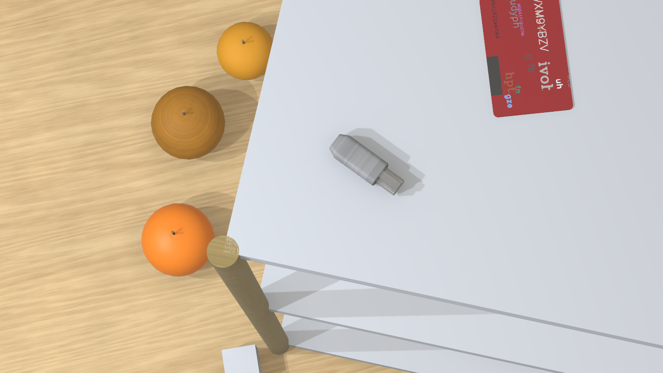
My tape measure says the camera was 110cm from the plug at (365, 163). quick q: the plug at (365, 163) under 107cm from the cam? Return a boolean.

False

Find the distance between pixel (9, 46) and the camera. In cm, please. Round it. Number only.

175

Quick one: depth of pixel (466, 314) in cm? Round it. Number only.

137

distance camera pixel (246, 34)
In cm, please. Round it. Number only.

168

